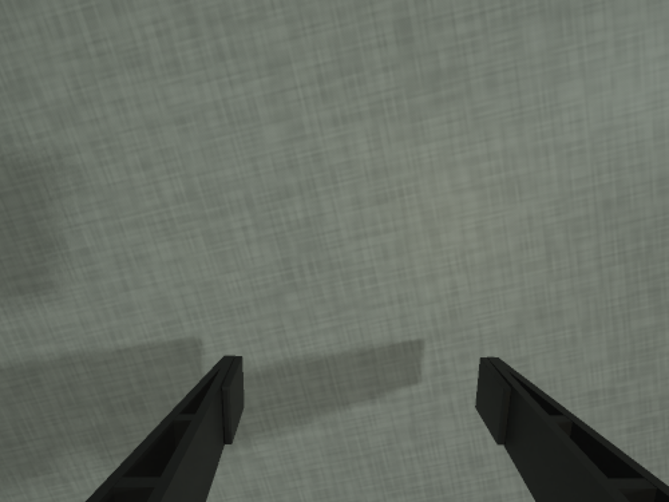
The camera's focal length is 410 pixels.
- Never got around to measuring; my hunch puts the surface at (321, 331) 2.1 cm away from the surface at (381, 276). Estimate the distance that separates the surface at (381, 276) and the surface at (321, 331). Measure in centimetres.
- It's about 2.6 cm.
